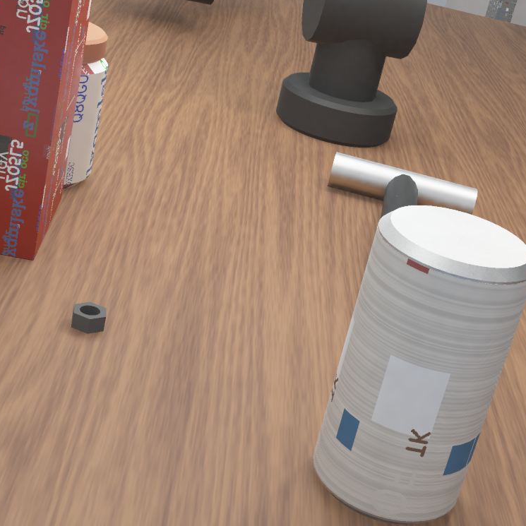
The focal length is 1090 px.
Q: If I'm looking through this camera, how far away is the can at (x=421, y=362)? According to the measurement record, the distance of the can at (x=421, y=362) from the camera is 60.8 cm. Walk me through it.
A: Distance from the camera = 60.8 cm (as stated)
There's nothing to calculate: the depth is 60.8 cm.
